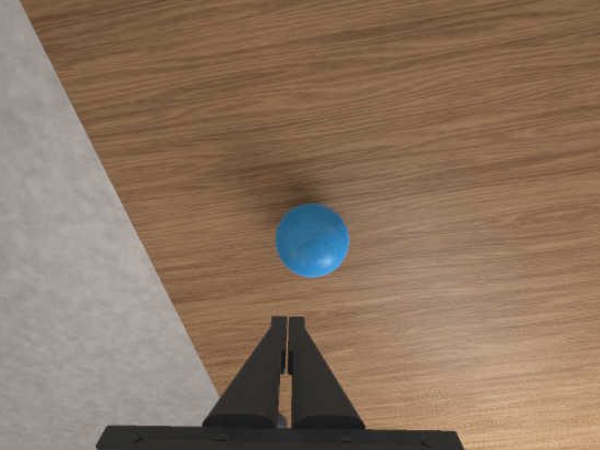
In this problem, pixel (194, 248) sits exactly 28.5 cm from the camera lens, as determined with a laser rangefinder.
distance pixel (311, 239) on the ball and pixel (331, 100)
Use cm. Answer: approx. 11.6 cm
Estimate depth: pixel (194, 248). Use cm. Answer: 28.5 cm
